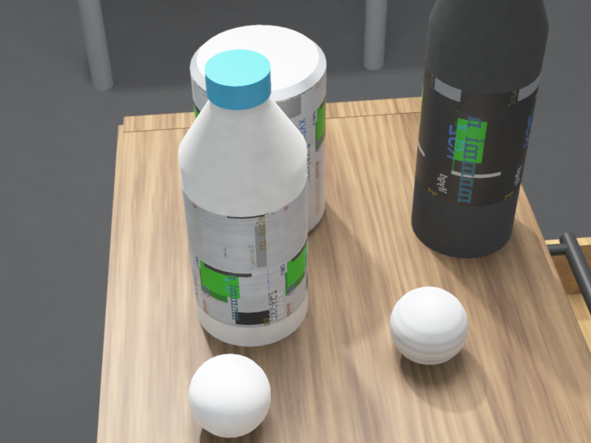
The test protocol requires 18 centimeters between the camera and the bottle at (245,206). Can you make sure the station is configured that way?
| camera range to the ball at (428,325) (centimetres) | 49 |
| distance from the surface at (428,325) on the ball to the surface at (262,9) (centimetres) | 110 |
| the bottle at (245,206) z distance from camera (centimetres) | 46 |
